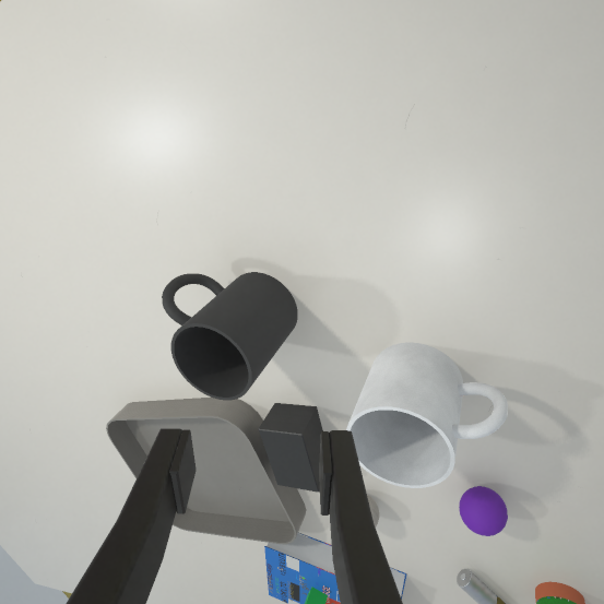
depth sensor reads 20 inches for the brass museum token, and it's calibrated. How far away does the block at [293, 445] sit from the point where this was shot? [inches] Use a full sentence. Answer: In camera coordinates, the block at [293, 445] has a depth of 17.2 inches.
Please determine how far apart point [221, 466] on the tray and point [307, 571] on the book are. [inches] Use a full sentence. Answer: Taking depth into account, point [221, 466] on the tray and point [307, 571] on the book are 6.9 inches apart.
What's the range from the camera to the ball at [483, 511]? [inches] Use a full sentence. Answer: The camera is separated from the ball at [483, 511] by 15.5 inches.
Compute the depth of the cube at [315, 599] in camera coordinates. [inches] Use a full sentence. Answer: The range from the camera to the cube at [315, 599] is 22.2 inches.
